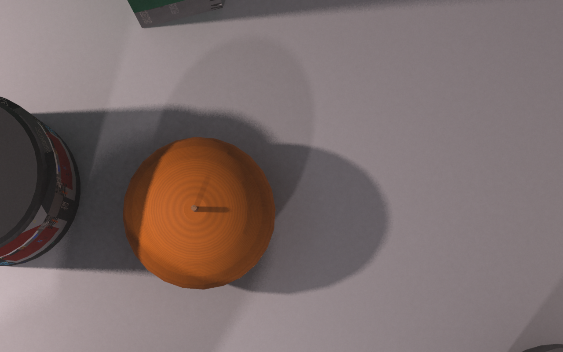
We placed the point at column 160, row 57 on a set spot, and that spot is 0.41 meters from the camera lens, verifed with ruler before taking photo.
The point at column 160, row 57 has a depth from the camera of 0.41 meters.
